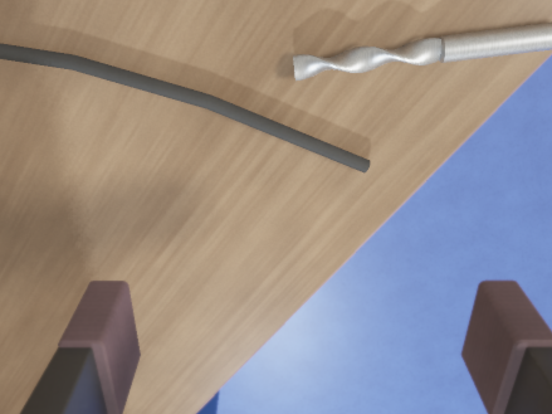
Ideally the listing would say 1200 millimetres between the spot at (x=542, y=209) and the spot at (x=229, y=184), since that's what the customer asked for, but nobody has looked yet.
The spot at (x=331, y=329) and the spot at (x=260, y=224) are 880 millimetres apart.
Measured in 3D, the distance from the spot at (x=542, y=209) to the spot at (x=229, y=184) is 865 millimetres.
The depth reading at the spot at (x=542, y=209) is 927 millimetres.
